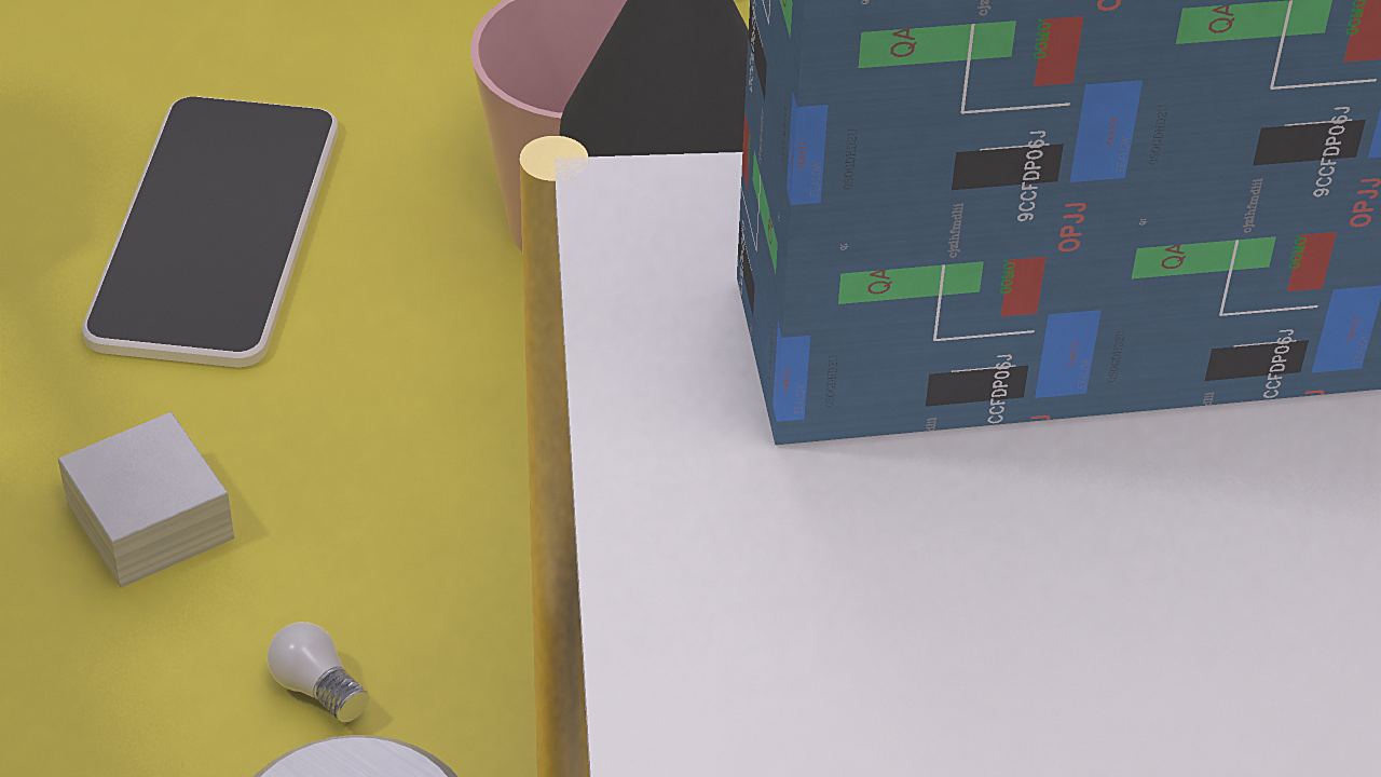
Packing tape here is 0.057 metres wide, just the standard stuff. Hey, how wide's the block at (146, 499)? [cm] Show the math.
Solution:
Depth ≈ 99.2 cm
Edges: (81, 526), (211, 470)
Size in pixels = √((211 − 81)² + (526 − 470)²) = 142 px
Focal length ≈ 2750 px
Physical size = depth × size in pixels / focal length = 99.2 × 142 / 2750 = 5.1 cm
